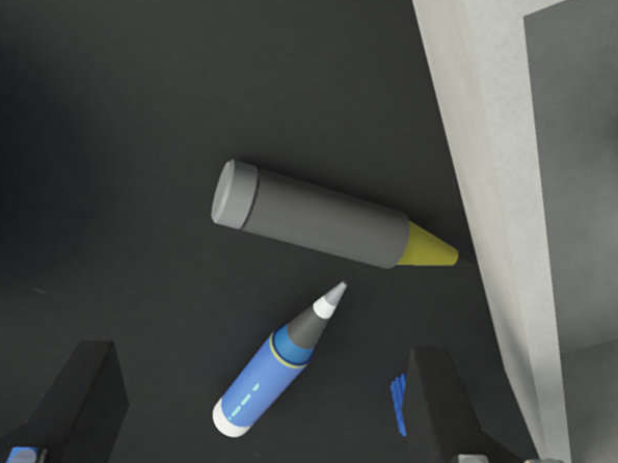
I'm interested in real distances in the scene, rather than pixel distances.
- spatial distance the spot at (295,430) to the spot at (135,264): 13.5cm
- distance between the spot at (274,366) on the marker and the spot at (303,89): 10.5cm
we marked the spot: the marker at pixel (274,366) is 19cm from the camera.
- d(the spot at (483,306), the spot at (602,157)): 7.3cm
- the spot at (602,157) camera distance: 15.1cm
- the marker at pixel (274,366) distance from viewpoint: 19cm
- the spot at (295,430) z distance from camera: 25.8cm
